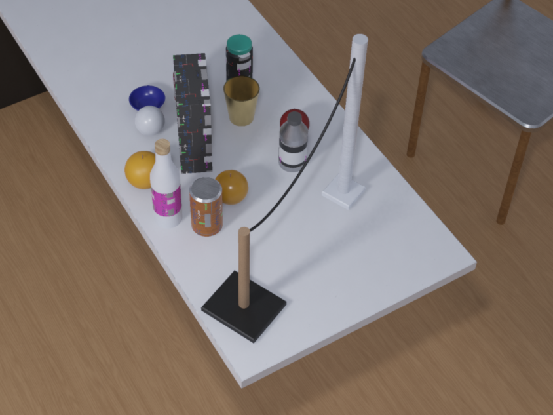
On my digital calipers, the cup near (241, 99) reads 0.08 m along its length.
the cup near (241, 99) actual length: 0.08 m
